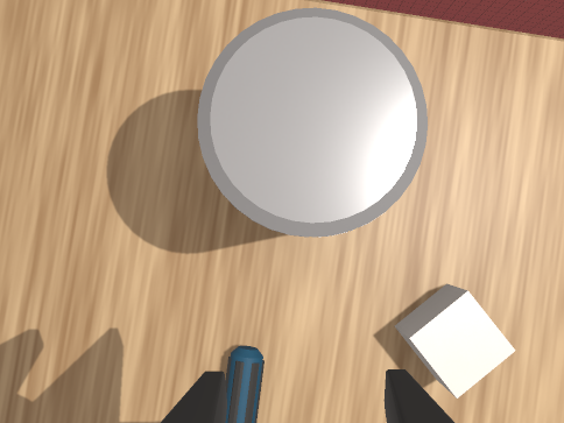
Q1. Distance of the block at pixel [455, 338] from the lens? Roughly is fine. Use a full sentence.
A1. The depth at the block at pixel [455, 338] is 0.27 metres.

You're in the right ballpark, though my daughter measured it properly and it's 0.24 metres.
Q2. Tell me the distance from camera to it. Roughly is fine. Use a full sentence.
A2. The z-distance from the camera to the block at pixel [455, 338] is 0.24 metres.

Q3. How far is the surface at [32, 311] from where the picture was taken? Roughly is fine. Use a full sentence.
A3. The camera sees the surface at [32, 311] at a depth of 0.27 metres.

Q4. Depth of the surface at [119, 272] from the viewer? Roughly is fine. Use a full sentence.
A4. The surface at [119, 272] sits 0.27 metres from the camera.

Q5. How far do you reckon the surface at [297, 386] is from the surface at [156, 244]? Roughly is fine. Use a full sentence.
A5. Between the surface at [297, 386] and the surface at [156, 244], the distance is 0.08 metres.

